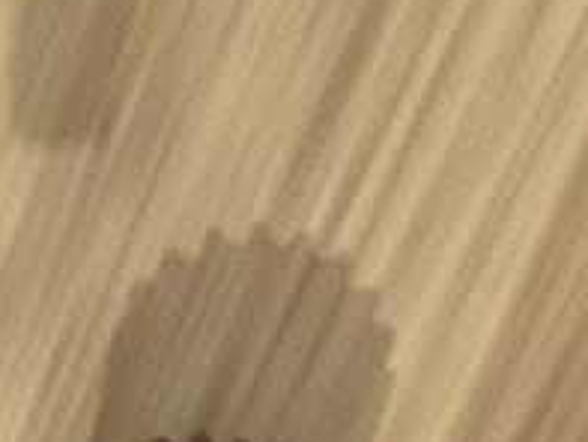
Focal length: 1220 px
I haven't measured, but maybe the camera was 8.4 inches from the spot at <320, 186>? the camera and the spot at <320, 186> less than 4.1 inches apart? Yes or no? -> no
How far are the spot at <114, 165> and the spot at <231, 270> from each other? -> 0.8 inches
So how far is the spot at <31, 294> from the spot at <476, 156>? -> 2.5 inches
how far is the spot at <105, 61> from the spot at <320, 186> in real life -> 1.3 inches
